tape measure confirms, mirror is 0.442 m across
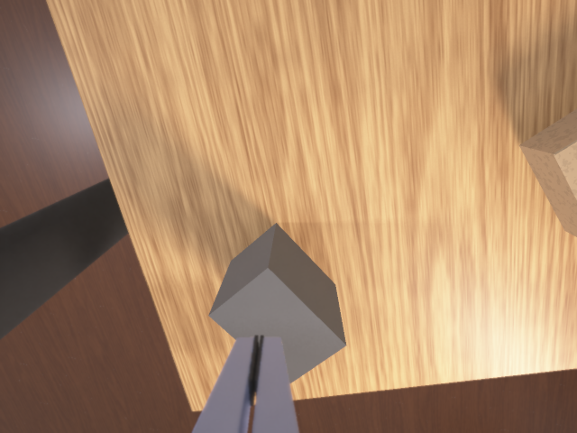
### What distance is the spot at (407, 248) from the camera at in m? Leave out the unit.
0.274

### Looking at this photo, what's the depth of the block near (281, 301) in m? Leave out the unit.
0.209

